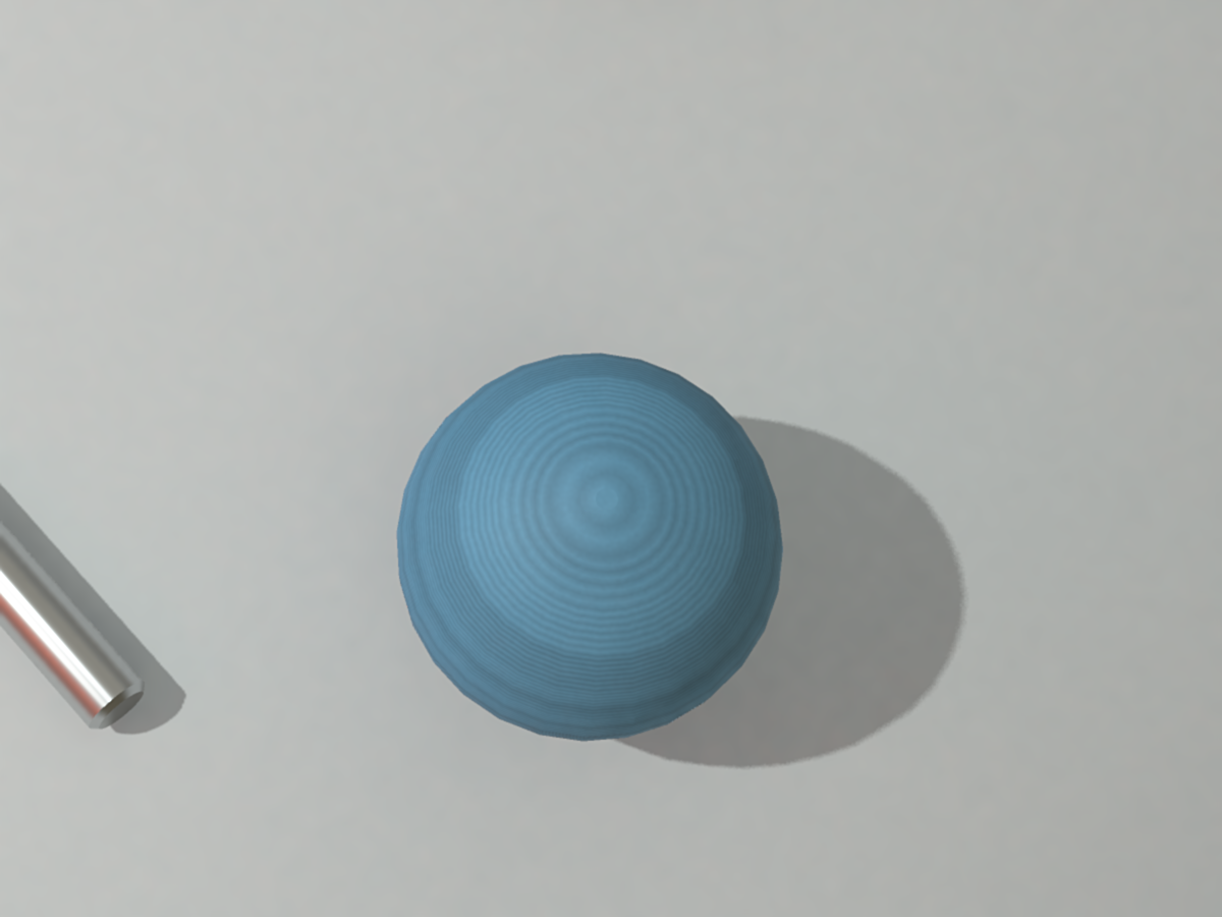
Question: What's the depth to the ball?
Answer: Around 210mm

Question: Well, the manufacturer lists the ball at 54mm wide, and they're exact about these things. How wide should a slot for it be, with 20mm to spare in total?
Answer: 74mm

